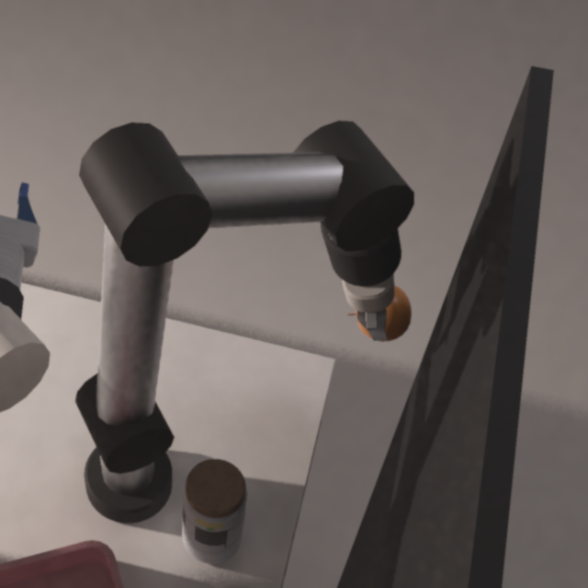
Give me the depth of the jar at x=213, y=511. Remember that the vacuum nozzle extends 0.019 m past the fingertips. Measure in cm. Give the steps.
Actual size ≈ 6.7 cm
Edge pixels: (183, 510), (245, 512)
Apparent size = sqrt((245 - 183)^2 + (512 - 510)^2) = 62 px
Focal length ≈ 980 px
Distance from the camera = focal length * actual size / apparent size = 980 * 6.7 / 62 = 105.9 cm
